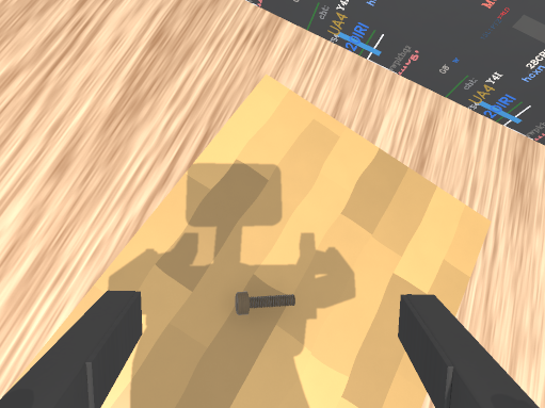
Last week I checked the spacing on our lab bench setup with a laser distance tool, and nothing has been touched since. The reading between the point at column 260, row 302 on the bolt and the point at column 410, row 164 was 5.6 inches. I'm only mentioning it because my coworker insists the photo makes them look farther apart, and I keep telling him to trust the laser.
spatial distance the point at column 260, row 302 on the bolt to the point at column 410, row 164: 5.6 inches
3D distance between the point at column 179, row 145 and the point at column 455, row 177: 7.3 inches
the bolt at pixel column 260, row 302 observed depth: 9.6 inches
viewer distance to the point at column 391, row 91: 12.9 inches
